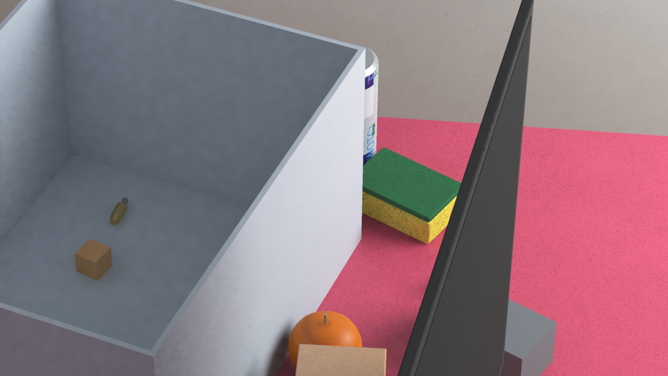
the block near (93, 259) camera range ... 1.98 meters
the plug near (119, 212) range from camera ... 2.05 meters
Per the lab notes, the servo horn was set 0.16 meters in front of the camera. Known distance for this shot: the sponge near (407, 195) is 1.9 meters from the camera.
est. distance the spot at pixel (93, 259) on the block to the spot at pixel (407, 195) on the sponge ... 0.27 meters
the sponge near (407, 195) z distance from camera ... 1.9 meters
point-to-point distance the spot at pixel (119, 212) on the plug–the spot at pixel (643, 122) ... 0.65 meters
